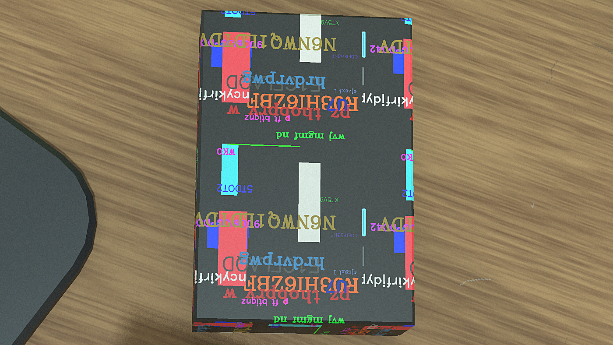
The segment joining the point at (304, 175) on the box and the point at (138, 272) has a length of 6.2 cm.
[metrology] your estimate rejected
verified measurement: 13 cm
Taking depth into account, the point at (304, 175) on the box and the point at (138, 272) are 13 cm apart.
